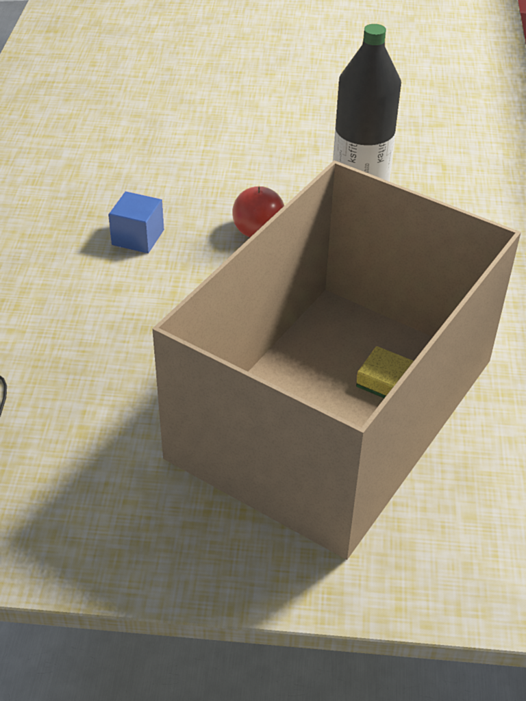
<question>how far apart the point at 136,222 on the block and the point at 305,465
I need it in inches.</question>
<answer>It comes to 21.9 inches.</answer>
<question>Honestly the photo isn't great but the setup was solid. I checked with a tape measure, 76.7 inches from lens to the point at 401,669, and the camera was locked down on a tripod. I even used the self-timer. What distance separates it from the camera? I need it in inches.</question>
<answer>No need to estimate: it's 76.7 inches.</answer>
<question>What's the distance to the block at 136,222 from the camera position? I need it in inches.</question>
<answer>That's 59.5 inches.</answer>
